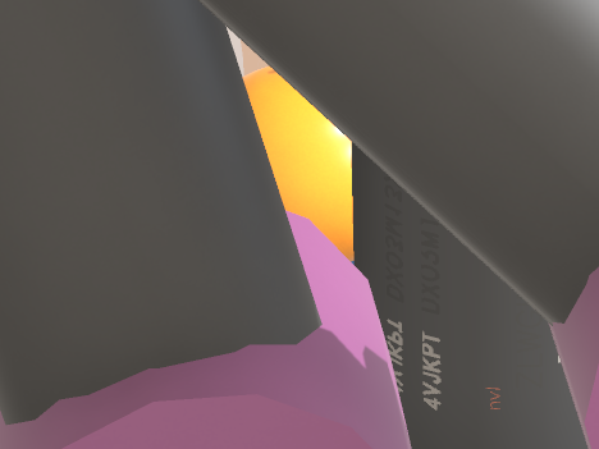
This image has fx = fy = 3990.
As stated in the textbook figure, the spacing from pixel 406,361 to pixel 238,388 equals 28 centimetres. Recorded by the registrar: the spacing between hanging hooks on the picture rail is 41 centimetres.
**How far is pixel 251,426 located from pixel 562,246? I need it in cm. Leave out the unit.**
6.6

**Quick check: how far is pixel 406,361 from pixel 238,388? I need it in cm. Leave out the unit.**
28

